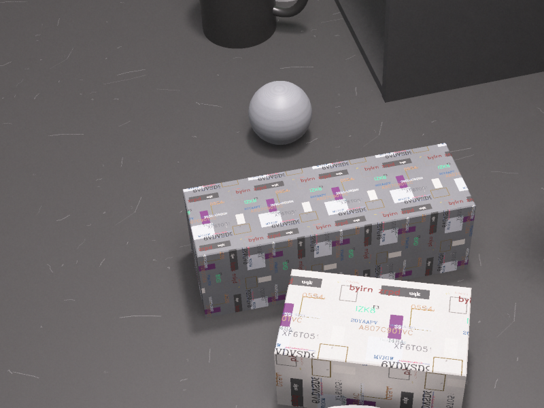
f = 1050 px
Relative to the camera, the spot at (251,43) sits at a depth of 105.2 cm.
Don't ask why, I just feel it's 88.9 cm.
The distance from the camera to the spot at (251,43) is 105.2 cm.
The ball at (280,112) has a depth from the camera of 91.2 cm.
